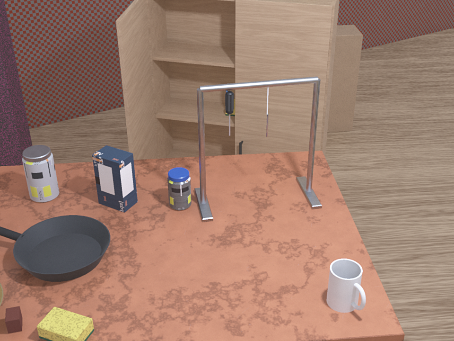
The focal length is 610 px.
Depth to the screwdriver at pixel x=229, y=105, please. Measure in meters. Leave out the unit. 1.6
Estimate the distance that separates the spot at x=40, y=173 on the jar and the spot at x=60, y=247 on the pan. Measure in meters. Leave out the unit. 0.25
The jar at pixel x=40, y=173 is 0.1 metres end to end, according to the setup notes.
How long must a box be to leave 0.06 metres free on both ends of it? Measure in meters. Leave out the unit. 0.22
